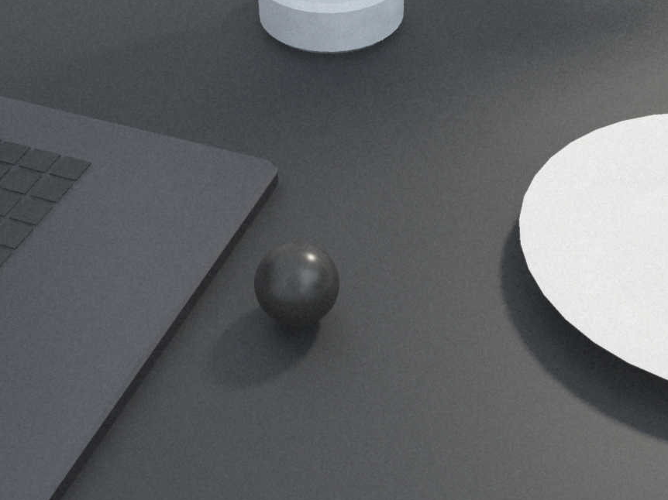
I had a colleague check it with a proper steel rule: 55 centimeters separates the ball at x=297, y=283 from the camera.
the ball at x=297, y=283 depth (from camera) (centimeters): 55
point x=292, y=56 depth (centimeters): 75
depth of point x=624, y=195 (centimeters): 63
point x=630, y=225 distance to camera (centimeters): 62
